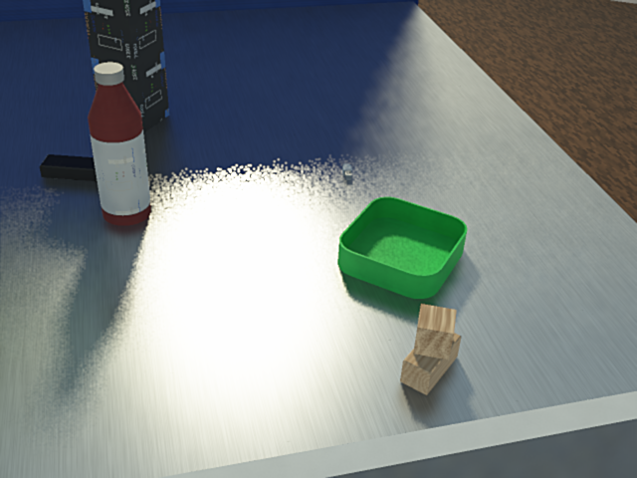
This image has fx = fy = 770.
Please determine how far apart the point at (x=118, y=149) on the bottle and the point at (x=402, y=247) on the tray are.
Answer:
339 mm
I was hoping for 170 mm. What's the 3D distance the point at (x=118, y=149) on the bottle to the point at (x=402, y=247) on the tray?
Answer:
339 mm
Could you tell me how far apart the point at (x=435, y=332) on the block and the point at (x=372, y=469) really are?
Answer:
276 mm
